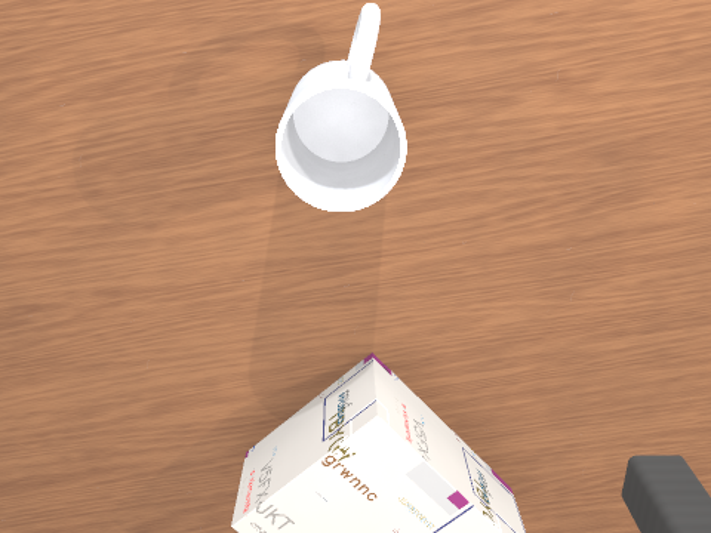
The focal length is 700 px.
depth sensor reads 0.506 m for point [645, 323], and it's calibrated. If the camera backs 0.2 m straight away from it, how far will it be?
0.706 m
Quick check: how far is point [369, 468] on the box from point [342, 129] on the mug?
0.217 m
